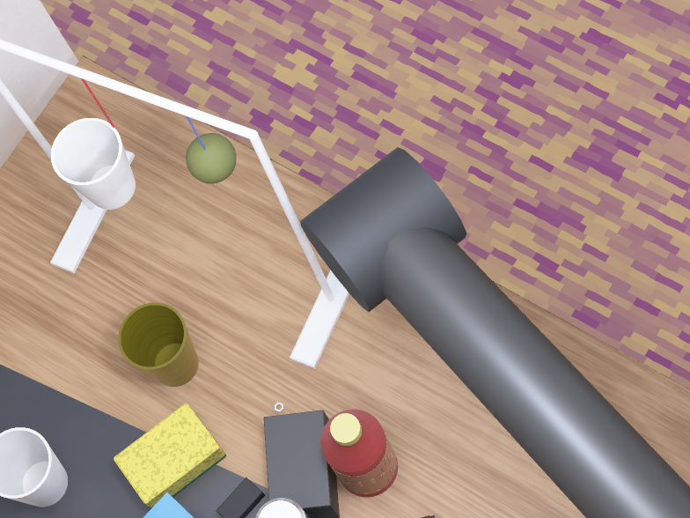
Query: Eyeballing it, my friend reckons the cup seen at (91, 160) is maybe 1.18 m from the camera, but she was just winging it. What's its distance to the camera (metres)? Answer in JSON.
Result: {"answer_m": 1.72}
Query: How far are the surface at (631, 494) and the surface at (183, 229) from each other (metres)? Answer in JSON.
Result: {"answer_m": 0.81}
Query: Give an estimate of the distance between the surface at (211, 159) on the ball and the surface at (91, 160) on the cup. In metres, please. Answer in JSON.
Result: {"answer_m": 0.18}
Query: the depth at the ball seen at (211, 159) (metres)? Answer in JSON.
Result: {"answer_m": 1.59}
